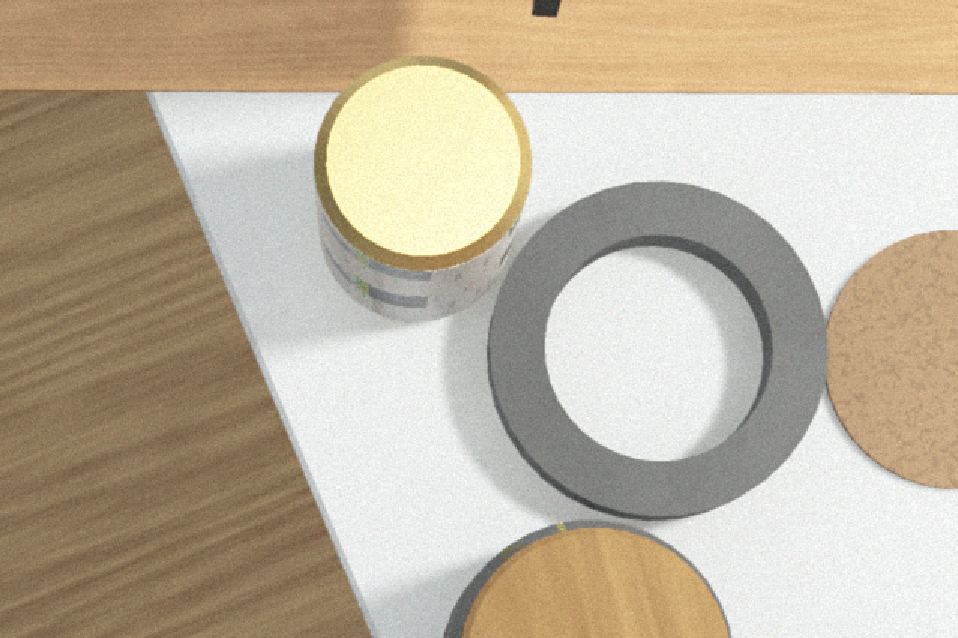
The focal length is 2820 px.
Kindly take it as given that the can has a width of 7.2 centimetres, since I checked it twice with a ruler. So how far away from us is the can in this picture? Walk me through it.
Actual size = 7.2 cm (as stated)
Edge pixels: (316, 189), (527, 189)
Size in the image = 527 - 316 = 211 px
Depth = focal length * actual size / size in the image = 2820 * 7.2 / 211 = 96.2 cm
